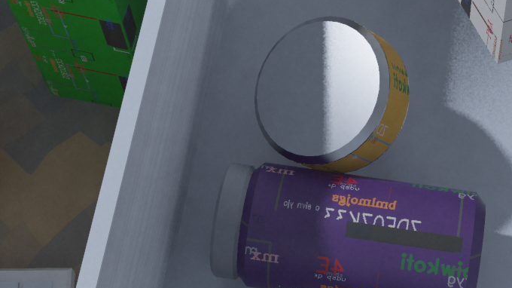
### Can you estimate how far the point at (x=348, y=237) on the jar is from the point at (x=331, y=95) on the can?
80 mm

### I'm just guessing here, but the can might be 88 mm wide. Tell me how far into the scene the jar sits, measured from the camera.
704 mm

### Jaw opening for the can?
87 mm

